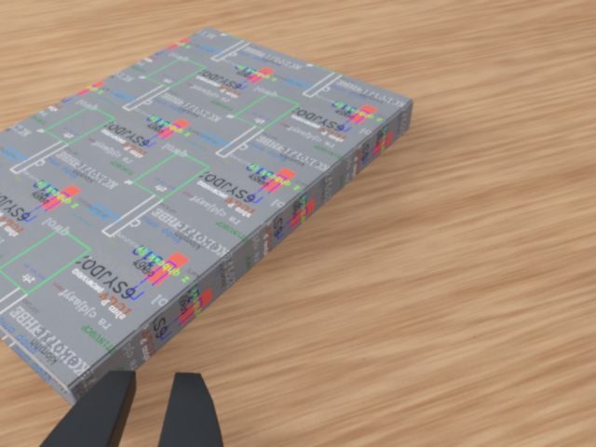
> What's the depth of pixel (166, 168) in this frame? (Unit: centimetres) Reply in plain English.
23.5 cm, roughly.
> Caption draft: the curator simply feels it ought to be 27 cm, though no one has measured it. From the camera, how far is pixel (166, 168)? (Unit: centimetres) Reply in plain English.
Close to 23.5 cm.
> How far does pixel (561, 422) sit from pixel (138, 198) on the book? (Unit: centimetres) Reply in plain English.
Estimated: 16 cm.
